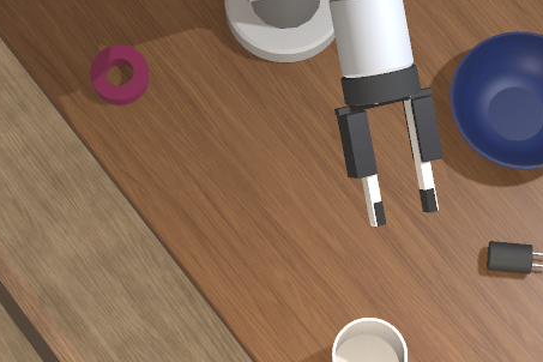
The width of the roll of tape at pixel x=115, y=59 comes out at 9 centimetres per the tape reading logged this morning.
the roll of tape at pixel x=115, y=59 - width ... 9 centimetres
